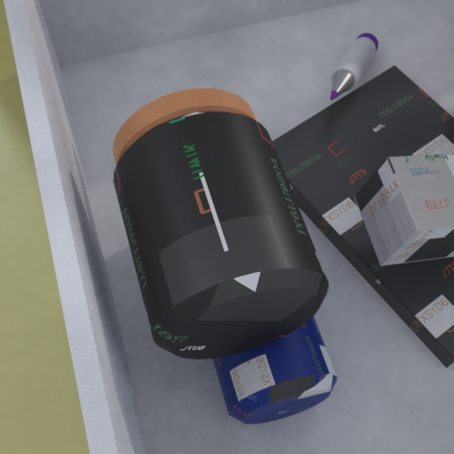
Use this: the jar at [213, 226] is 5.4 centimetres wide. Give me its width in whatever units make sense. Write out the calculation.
Physical size = 5.4 cm (your figure)
No estimate is needed, so the answer is 5.4 cm.
